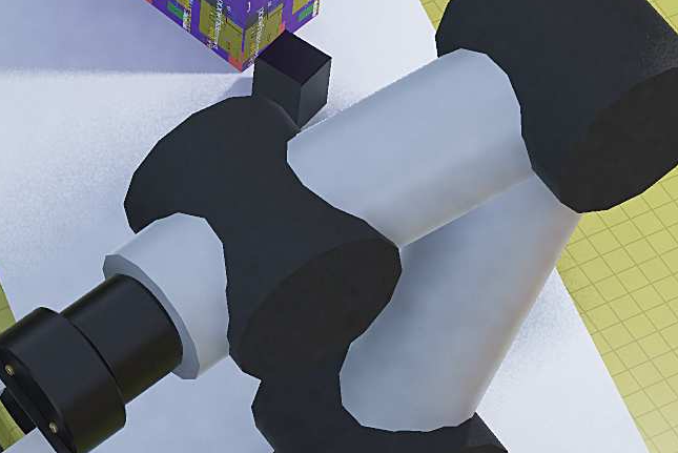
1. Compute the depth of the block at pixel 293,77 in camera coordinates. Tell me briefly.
Approximately 2.2 m.
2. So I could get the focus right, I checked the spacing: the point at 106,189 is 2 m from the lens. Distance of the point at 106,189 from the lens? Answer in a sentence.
It's 2 m away.
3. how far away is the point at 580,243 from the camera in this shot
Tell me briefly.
2 m.
